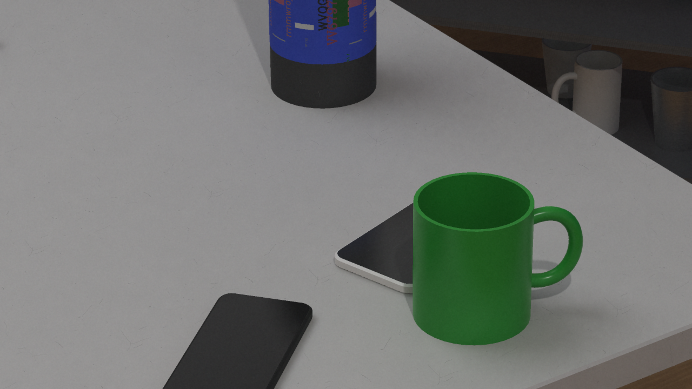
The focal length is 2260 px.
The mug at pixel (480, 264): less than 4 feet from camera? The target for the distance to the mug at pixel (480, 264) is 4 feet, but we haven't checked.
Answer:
No.
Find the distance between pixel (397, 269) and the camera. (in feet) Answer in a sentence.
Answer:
The z-distance from the camera to pixel (397, 269) is 5 feet.
